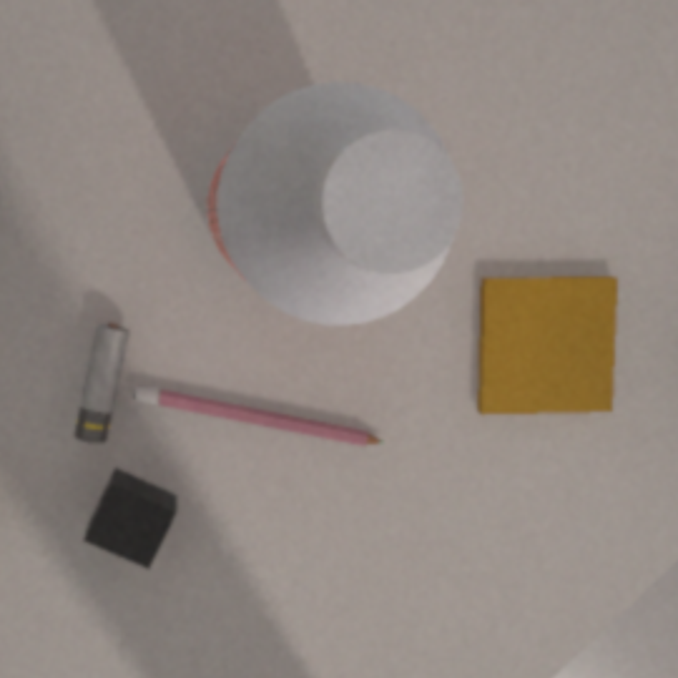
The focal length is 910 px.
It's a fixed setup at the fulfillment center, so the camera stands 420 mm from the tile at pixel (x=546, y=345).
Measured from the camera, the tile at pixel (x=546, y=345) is 420 mm away.
